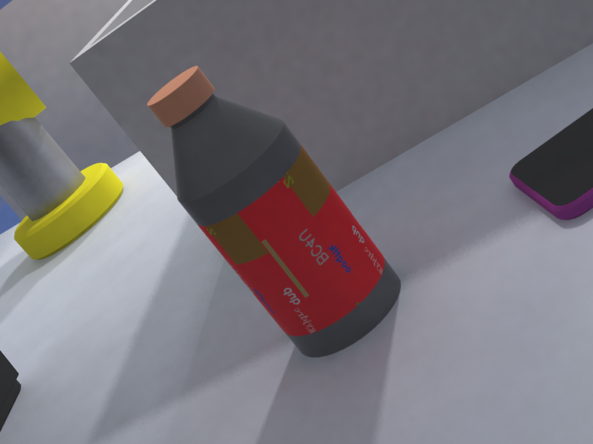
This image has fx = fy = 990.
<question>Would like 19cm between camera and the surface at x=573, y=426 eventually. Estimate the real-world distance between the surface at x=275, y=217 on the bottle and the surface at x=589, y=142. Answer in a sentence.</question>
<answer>The segment joining the surface at x=275, y=217 on the bottle and the surface at x=589, y=142 has a length of 15.7cm.</answer>
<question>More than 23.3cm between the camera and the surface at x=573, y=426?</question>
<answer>yes</answer>
